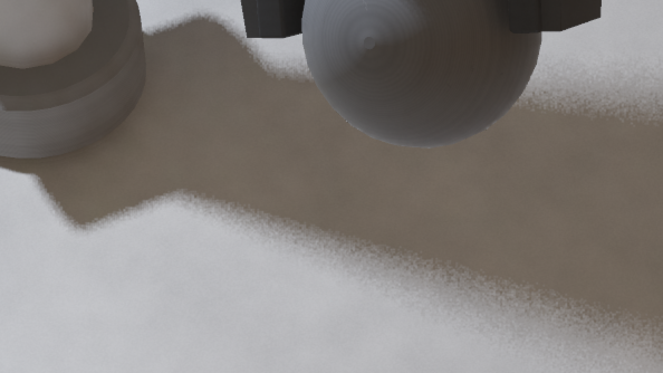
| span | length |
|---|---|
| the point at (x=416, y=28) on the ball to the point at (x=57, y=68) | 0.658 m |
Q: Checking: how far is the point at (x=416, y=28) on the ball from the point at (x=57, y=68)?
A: 0.658 m, as you mentioned.
